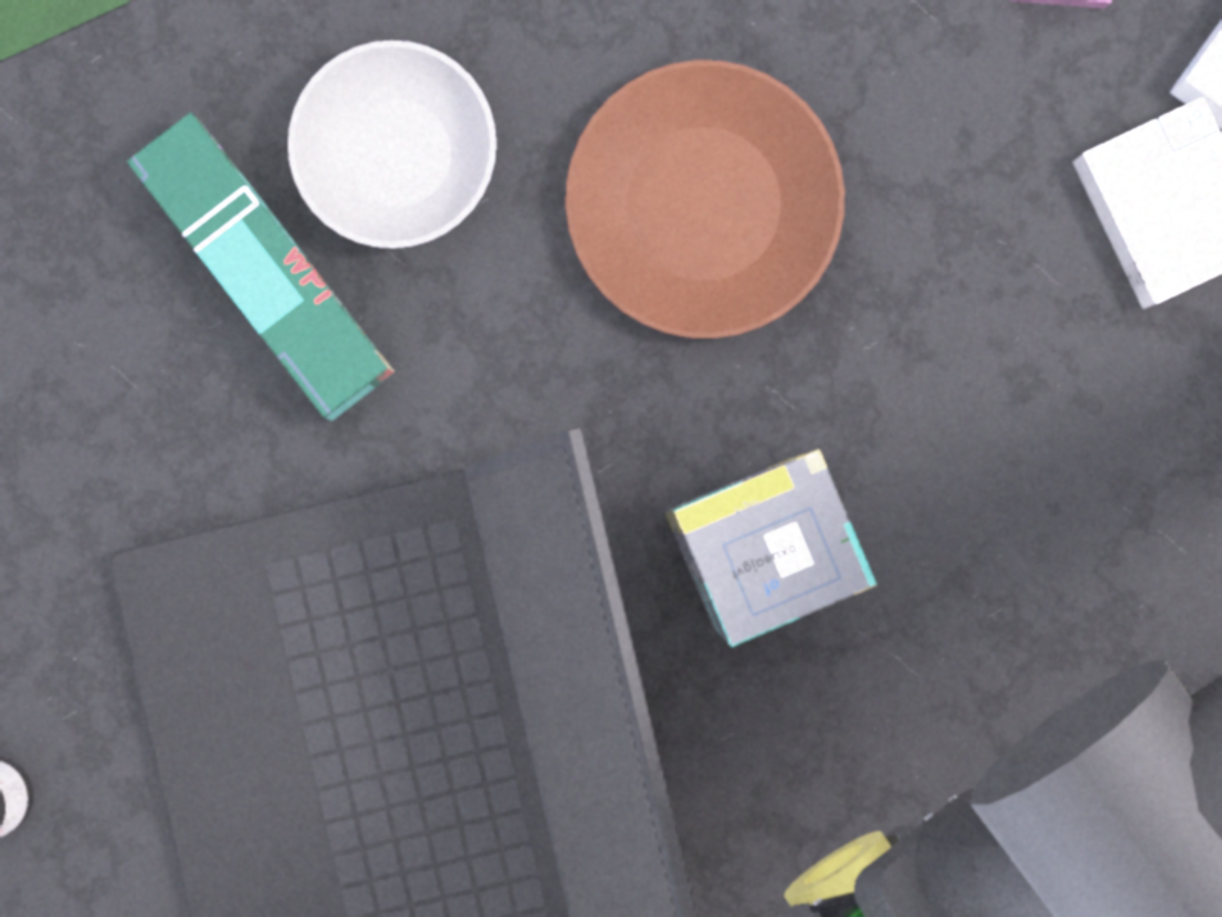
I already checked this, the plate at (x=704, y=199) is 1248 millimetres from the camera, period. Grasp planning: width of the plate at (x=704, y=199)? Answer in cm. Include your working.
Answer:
Distance ≈ 124.8 cm (from the question)
Opposite edges: (567, 199), (843, 199)
Size in pixels = 843 − 567 = 276 px
Focal length ≈ 2190 px
Real size = distance × size in pixels ÷ focal length = 124.8 × 276 ÷ 2190 = 15.7 cm
